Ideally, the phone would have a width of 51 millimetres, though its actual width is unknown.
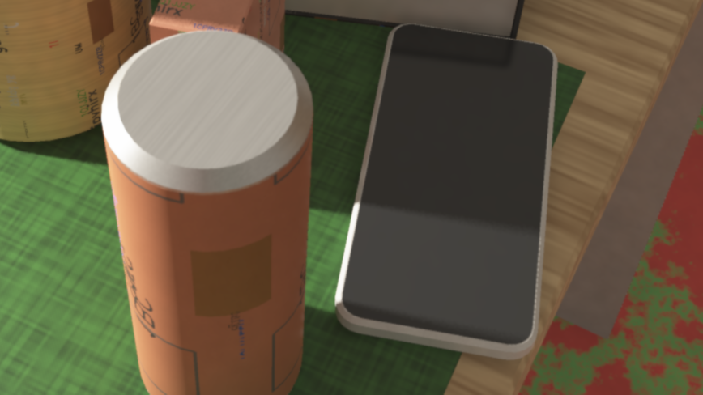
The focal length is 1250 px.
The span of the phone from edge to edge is 68 millimetres.
